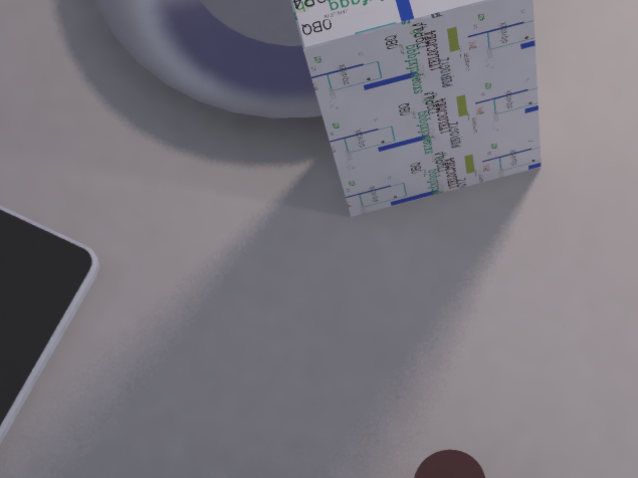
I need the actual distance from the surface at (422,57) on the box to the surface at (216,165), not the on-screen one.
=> 18.2 cm
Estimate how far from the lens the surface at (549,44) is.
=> 102 cm
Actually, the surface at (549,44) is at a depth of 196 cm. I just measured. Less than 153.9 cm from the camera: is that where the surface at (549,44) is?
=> no
